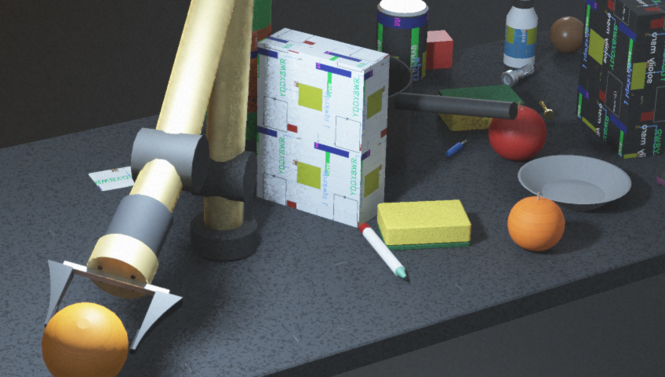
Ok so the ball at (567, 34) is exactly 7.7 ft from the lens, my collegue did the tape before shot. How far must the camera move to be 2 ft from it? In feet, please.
That would be 5.7 ft.

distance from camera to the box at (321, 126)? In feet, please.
The camera is 6.2 ft from the box at (321, 126).

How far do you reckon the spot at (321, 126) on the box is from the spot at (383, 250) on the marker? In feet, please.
Straight line: 0.5 ft.

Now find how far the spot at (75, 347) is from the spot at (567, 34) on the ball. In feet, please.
It comes to 3.6 ft.

